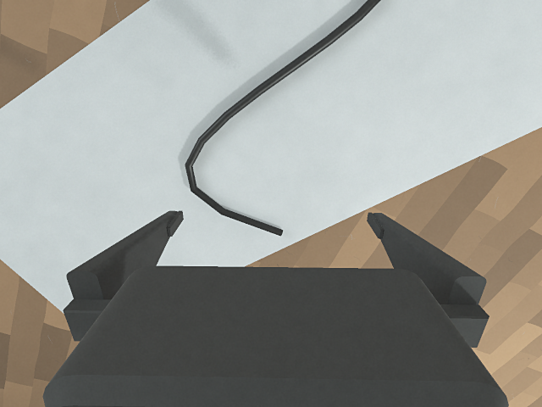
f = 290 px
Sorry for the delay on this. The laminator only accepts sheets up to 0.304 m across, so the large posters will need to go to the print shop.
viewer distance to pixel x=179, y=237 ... 0.264 m
